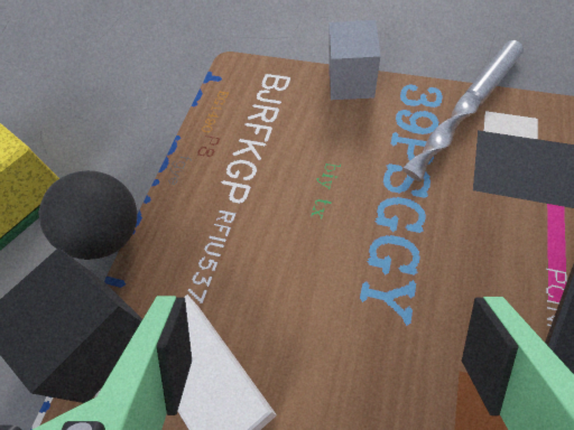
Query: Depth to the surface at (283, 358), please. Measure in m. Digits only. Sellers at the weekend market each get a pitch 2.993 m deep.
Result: 0.186
